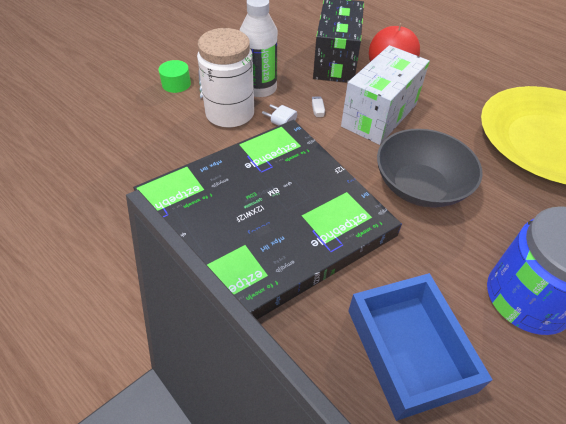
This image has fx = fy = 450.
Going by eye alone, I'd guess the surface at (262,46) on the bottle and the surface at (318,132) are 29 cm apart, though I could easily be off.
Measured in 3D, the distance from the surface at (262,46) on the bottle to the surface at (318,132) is 14 cm.
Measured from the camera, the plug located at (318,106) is 66 cm away.
